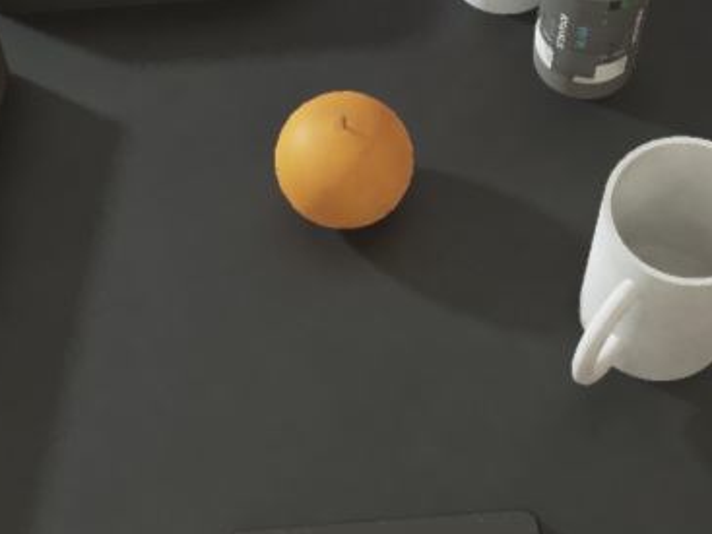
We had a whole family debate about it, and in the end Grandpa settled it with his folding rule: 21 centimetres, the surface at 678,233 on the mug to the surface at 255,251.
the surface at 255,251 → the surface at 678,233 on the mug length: 21 centimetres
